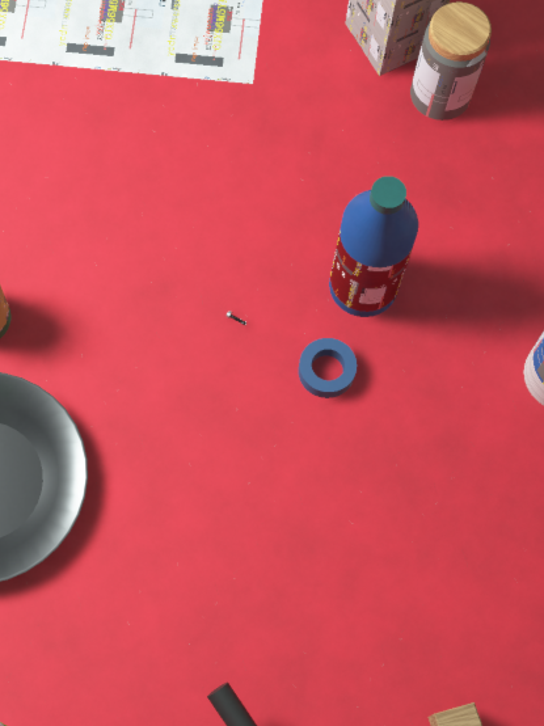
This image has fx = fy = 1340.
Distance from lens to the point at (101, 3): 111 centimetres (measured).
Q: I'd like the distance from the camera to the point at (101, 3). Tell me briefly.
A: It's 111 centimetres.
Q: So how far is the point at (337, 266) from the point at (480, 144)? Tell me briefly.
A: I get 19 centimetres.
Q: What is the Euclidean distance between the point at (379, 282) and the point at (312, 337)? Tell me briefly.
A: Straight line: 8 centimetres.
